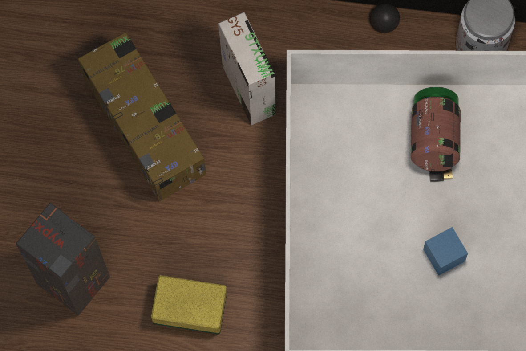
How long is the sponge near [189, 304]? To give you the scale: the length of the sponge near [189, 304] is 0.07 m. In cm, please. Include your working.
Actual size = 7.0 cm (given)
Answer: 7.0 cm
